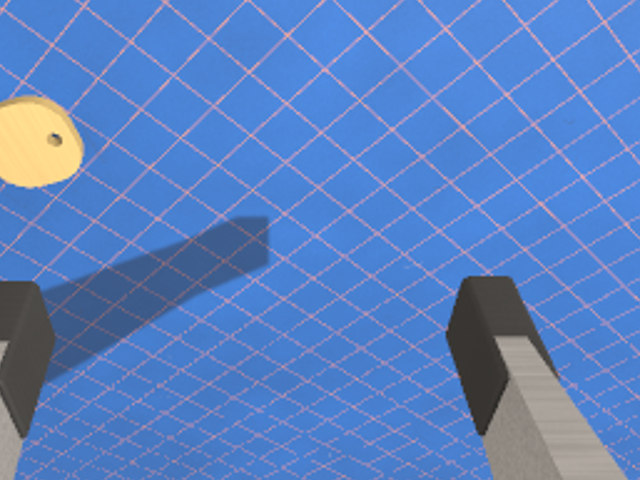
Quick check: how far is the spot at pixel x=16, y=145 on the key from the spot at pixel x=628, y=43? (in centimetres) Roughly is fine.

15 centimeters.

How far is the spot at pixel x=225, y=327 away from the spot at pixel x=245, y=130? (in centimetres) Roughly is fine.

8 centimeters.

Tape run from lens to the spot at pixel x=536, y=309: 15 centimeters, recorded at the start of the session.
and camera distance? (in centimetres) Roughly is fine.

15 centimeters.

